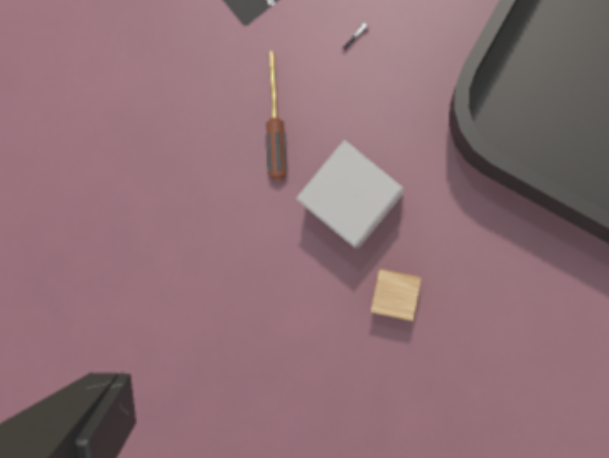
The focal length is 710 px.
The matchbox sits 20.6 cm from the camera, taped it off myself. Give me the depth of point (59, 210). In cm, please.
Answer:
48.2
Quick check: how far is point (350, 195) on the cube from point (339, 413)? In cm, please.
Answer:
14.4
